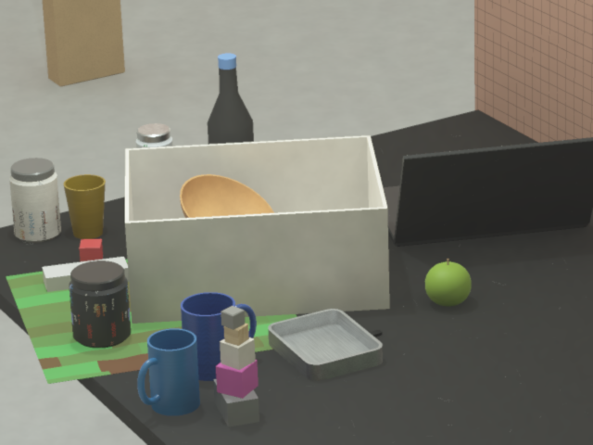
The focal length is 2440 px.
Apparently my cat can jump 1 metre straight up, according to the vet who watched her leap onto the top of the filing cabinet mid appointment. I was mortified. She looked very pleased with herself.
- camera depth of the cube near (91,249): 4 metres.
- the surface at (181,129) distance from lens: 6.4 metres.
